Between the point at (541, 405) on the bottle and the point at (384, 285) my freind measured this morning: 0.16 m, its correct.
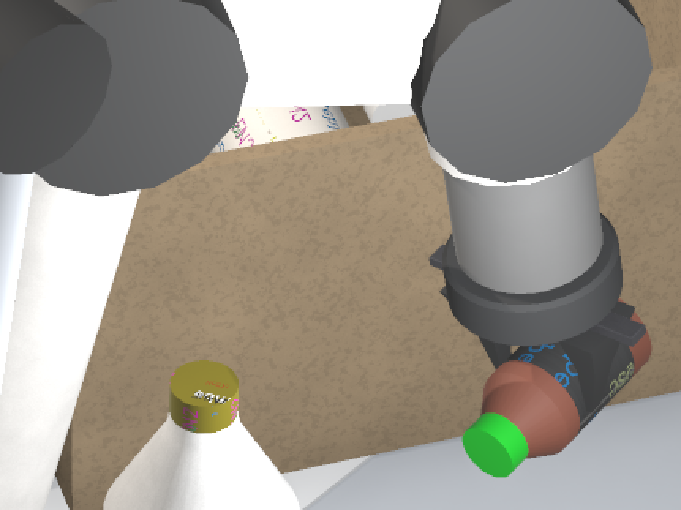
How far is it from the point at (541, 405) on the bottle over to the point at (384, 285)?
According to the information above, 0.16 m.
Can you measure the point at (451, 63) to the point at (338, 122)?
0.37 m
